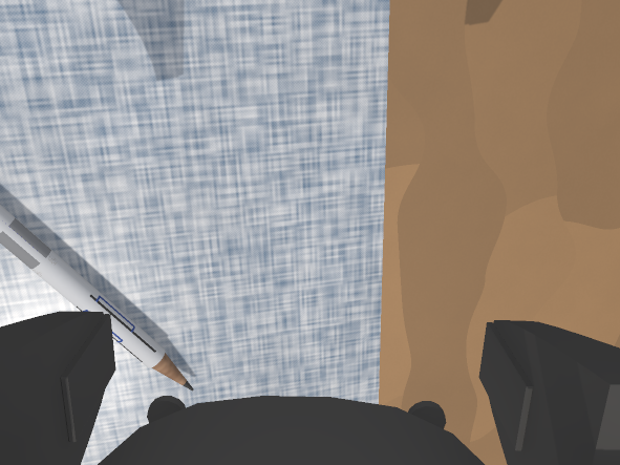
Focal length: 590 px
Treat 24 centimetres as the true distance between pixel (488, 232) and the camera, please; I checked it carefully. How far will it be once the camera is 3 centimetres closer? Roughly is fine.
21 centimetres
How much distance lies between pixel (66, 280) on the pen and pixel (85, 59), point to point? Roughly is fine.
approximately 7 centimetres
